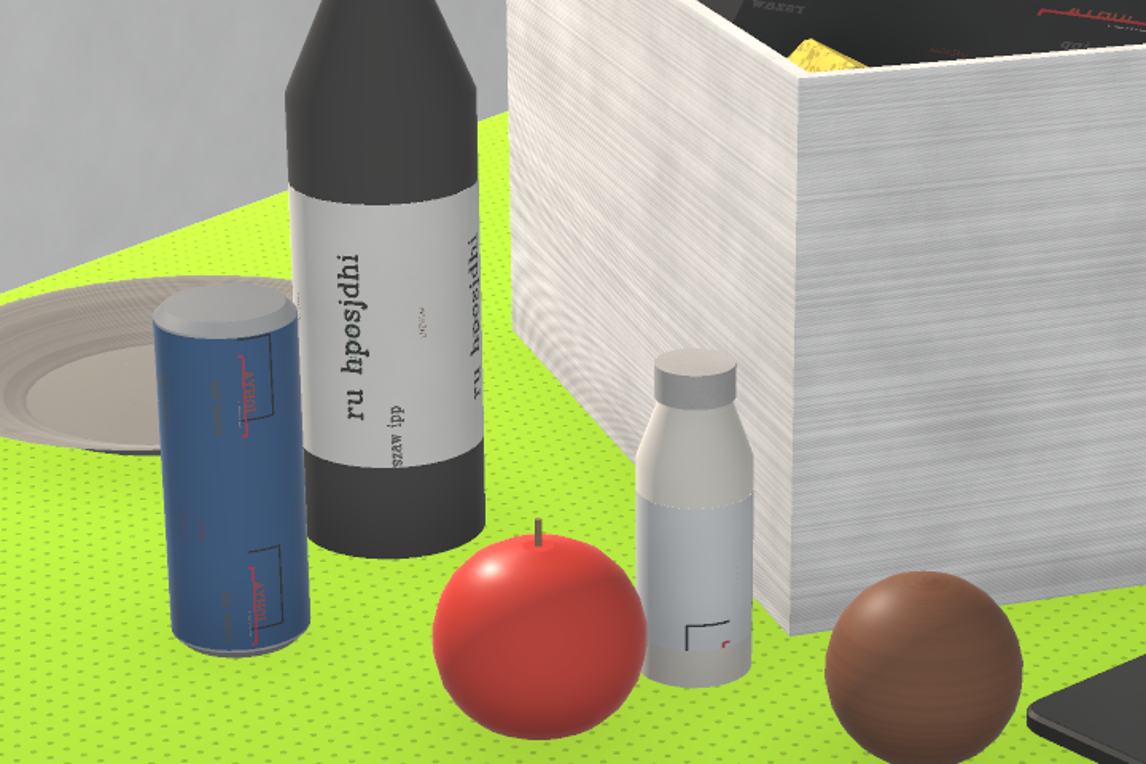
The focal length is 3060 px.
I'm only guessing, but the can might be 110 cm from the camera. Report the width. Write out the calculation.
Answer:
Depth ≈ 113.8 cm
Edge pixels: (162, 473), (302, 467)
Apparent size = √((302 - 162)² + (473 - 467)²) = 140 px
Real size = depth × apparent size / focal length = 113.8 × 140 / 3060 = 5.2 cm
